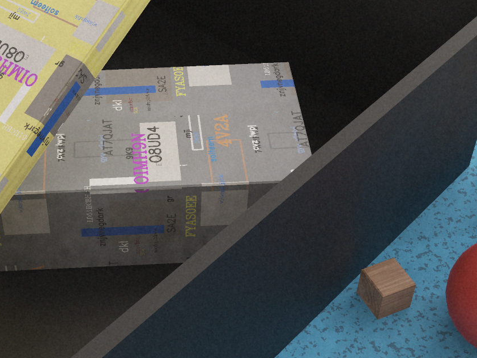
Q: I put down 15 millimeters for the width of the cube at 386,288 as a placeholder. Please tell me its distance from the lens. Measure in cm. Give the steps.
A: Actual size ≈ 2.8 cm
Endpoints: (361, 297), (410, 278)
Size in pixels = √((410 - 361)² + (297 - 278)²) = 53 px
Focal length ≈ 980 px
Depth = focal length × actual size / size in pixels = 980 × 2.8 / 53 = 51.8 cm
